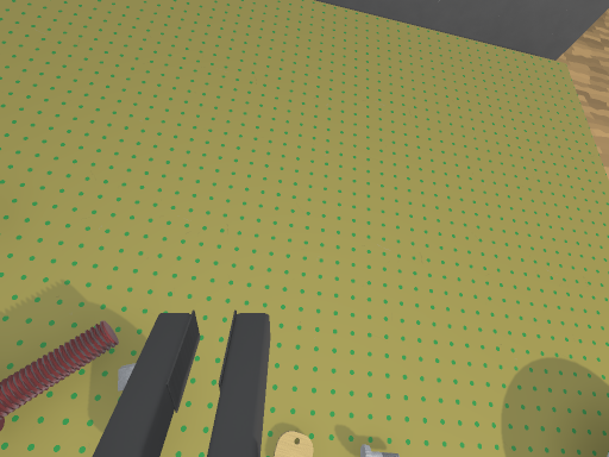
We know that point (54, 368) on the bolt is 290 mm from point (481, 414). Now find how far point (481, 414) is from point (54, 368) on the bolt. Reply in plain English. The Euclidean distance from point (54, 368) on the bolt to point (481, 414) measures 290 mm.
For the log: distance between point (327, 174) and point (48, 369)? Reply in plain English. The straight-line distance between point (327, 174) and point (48, 369) is 246 mm.
